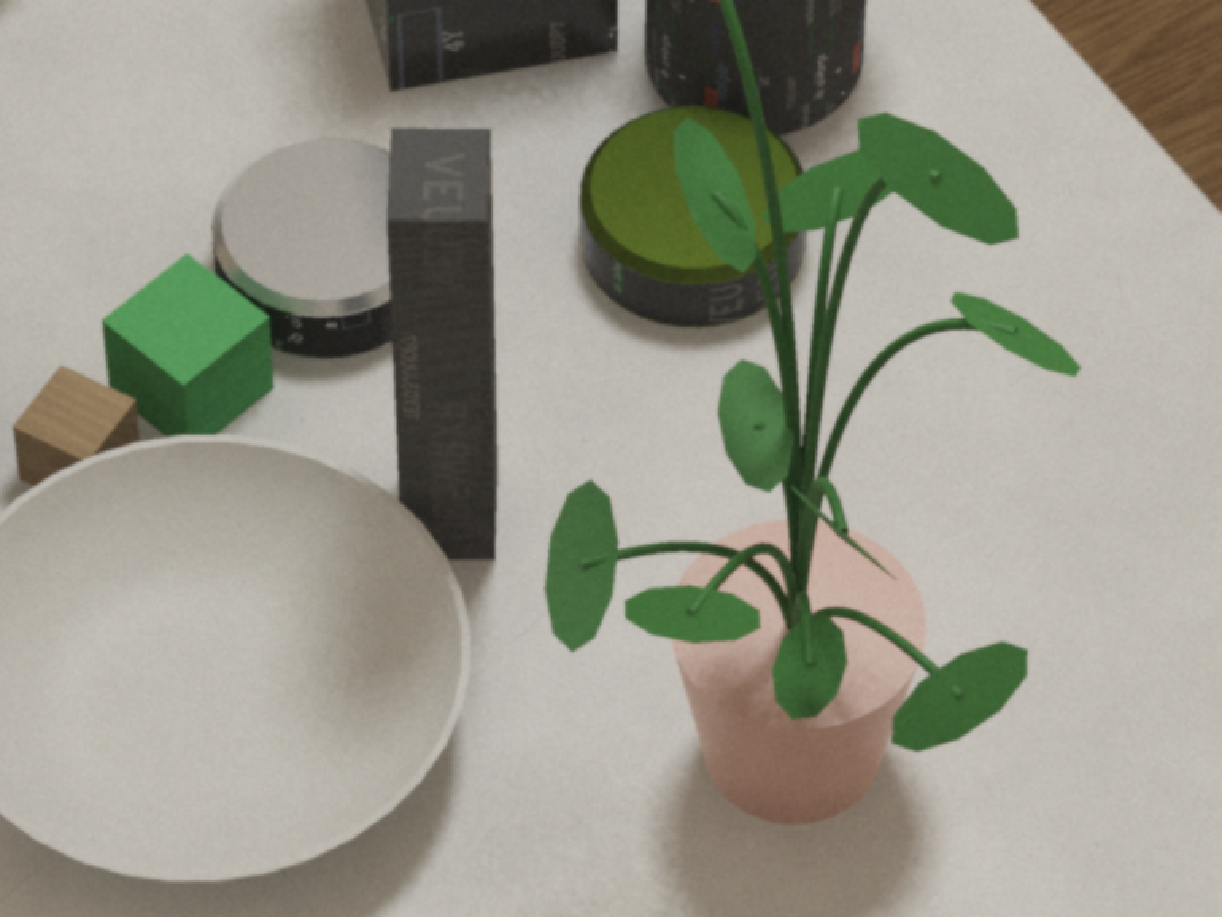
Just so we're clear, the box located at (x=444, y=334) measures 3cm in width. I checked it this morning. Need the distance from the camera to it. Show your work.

Physical span = 3.0 cm (your figure)
Edges: (392, 345), (494, 343)
Span in pixels = √((494 - 392)² + (345 - 343)²) = 102 px
Focal length ≈ 6190 px
Distance from the camera = focal length × physical span / span in pixels = 6190 × 3.0 / 102 = 182.1 cm
